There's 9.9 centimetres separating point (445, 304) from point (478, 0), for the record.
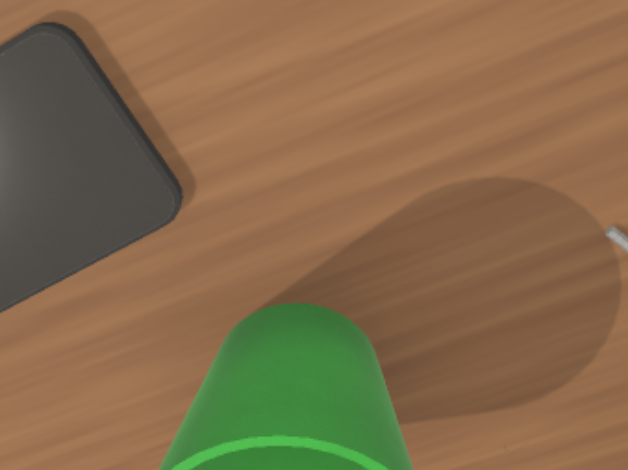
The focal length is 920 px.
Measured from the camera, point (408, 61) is 26.9 centimetres away.
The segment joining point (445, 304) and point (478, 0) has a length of 9.9 centimetres.
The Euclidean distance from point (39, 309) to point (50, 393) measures 3.4 centimetres.
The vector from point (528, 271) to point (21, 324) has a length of 17.1 centimetres.
